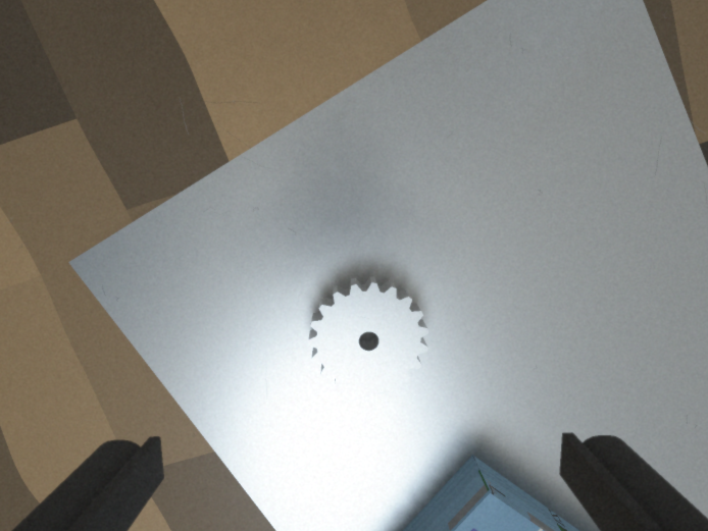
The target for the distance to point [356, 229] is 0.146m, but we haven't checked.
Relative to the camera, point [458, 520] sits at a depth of 0.202m.
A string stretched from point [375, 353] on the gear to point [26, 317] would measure 0.162m.
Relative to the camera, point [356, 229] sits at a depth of 0.198m.
